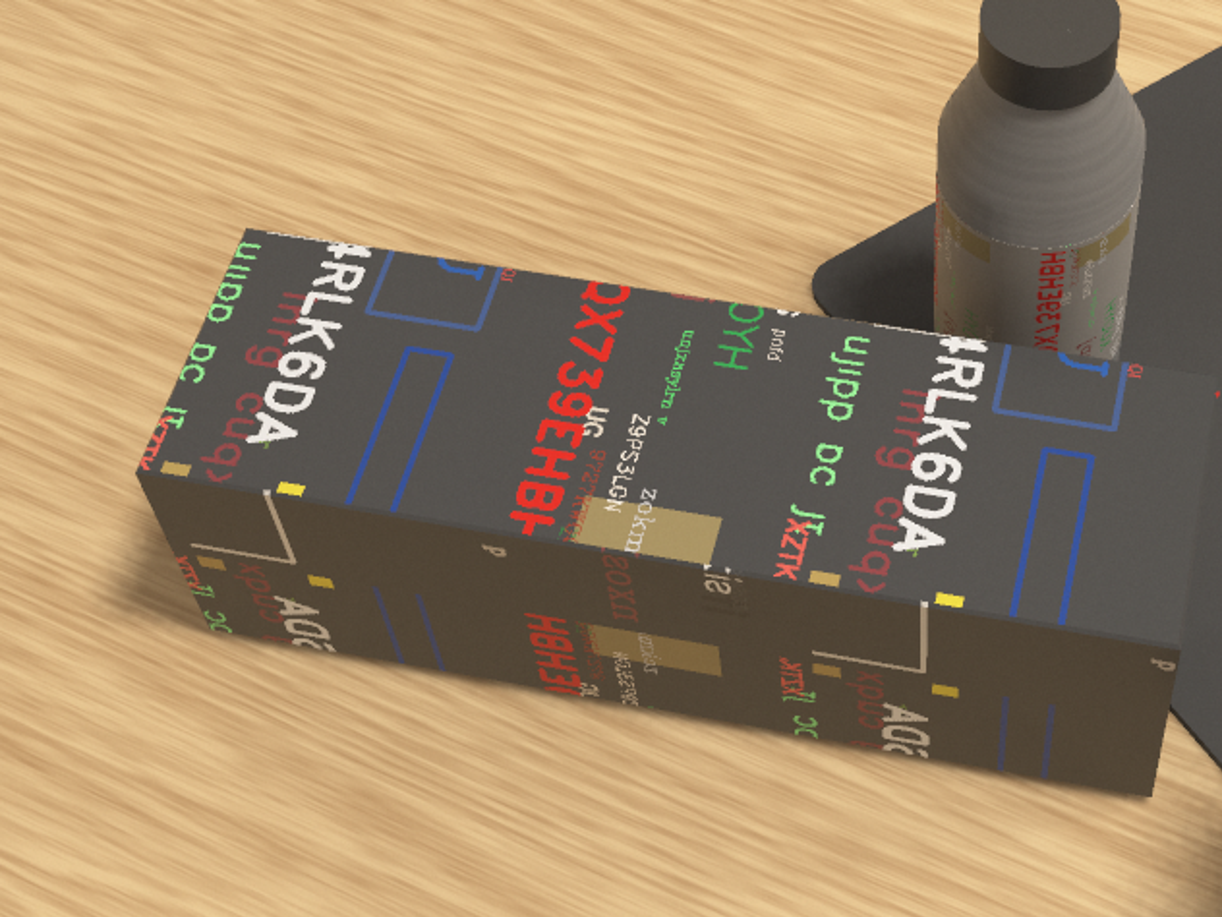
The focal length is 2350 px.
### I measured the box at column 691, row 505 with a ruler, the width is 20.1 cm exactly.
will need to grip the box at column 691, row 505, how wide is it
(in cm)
The true width of the box at column 691, row 505 is 20.1 cm.

